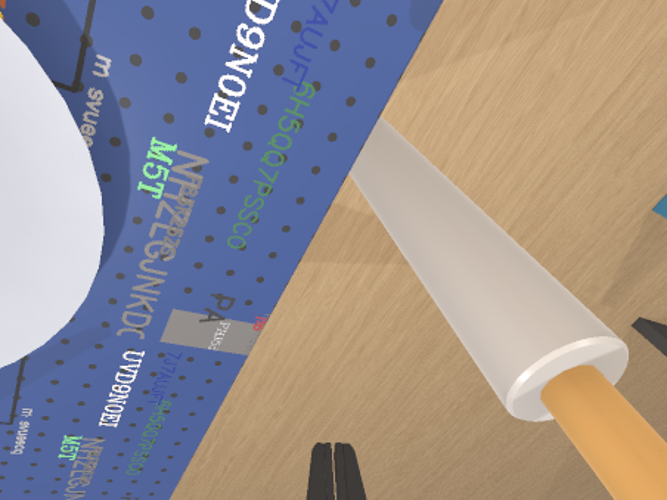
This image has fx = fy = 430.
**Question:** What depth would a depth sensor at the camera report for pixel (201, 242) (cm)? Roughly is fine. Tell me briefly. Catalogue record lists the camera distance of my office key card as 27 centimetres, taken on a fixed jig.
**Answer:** 19 centimetres or so.

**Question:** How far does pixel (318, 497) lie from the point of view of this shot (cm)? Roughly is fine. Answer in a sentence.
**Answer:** That's 10 centimetres.

